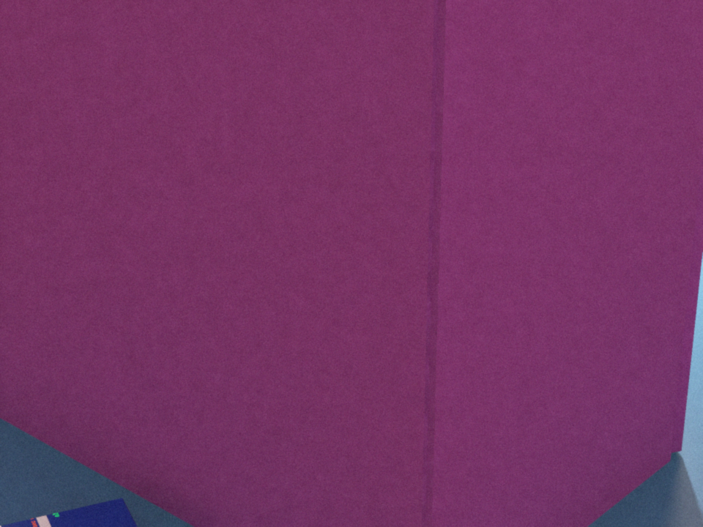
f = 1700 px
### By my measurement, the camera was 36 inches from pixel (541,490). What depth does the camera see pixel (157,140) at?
34.2 inches

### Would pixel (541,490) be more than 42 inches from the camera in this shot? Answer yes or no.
No

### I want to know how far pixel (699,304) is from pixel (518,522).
14 inches

